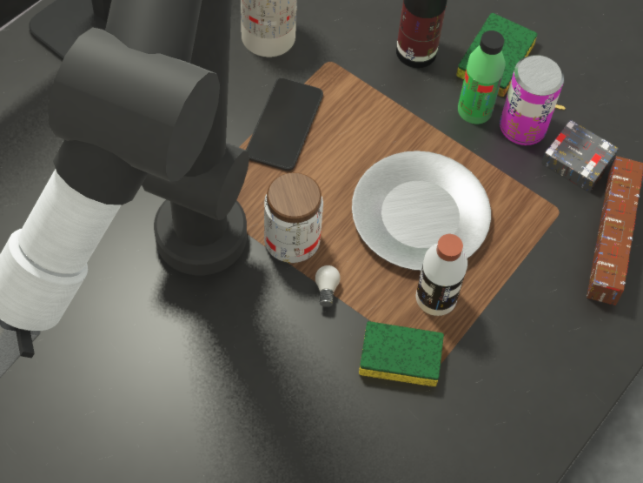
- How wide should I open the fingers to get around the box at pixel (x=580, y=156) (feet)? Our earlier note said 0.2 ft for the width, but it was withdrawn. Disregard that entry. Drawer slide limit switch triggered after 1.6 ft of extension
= 0.3
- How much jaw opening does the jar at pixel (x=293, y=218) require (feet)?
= 0.2
